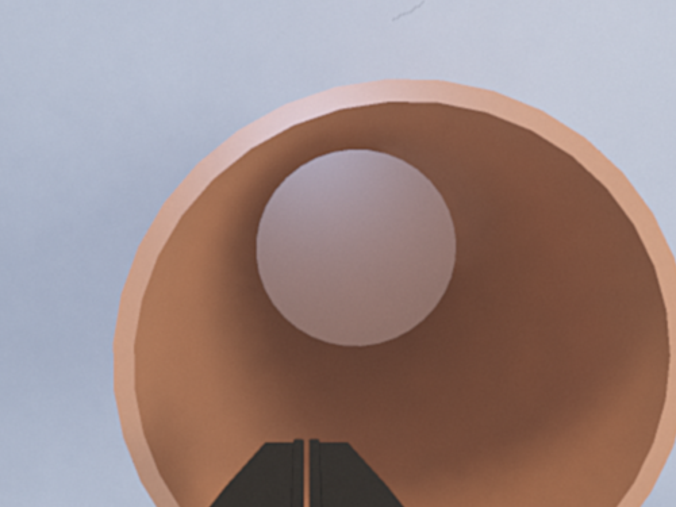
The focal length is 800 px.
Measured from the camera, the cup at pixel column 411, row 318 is 21.4cm away.
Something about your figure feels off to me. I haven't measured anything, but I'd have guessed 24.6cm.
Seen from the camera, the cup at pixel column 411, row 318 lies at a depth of 21.4cm.
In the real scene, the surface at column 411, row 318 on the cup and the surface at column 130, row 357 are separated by 11.2cm, point to point.
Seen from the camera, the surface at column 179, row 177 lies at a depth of 20.8cm.
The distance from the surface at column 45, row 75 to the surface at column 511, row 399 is 13.9cm.
